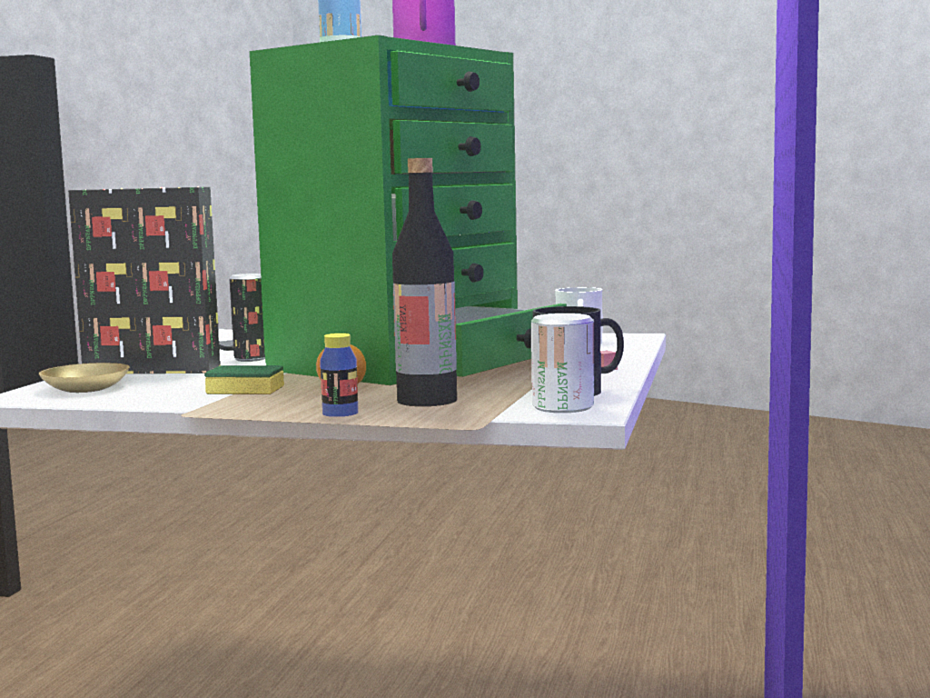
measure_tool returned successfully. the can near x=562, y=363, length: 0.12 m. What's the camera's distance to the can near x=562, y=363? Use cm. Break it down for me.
Physical span = 12.0 cm, as given
Edges: (562, 314), (562, 413)
Span in pixels = 413 − 314 = 99 px
Focal length ≈ 1110 px
Distance = focal length × physical span / span in pixels = 1110 × 12.0 / 99 = 134.5 cm
